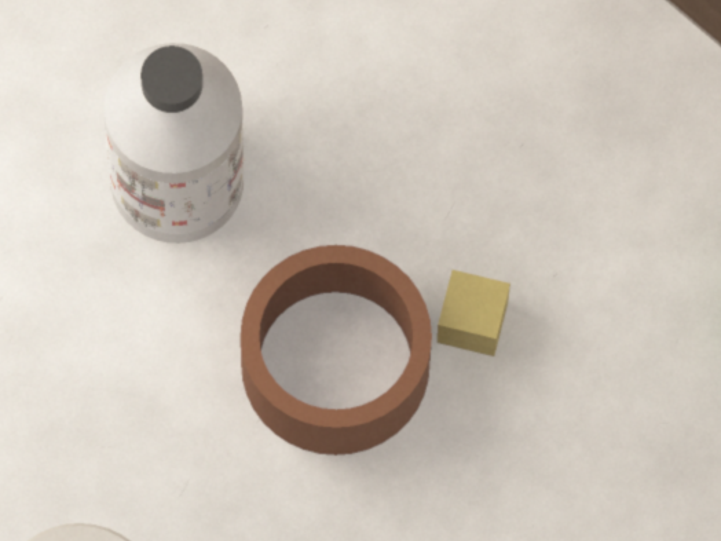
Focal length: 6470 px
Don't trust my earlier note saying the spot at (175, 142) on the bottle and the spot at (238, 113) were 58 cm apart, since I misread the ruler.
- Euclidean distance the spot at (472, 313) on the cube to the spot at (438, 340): 3 cm.
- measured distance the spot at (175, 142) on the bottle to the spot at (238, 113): 4 cm.
